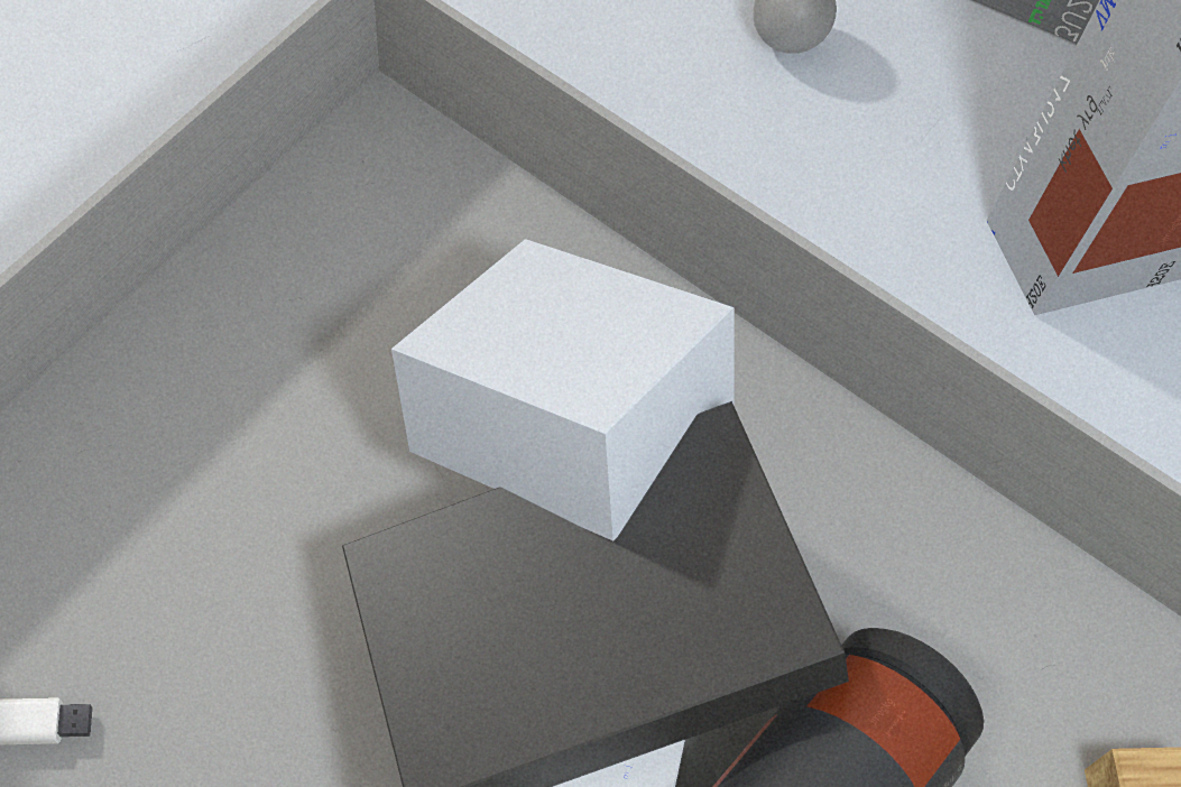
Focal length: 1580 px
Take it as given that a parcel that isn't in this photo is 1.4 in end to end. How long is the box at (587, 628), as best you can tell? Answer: roughly 6.2 in
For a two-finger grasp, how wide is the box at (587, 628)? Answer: roughly 3.8 in
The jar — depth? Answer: roughly 20.9 in
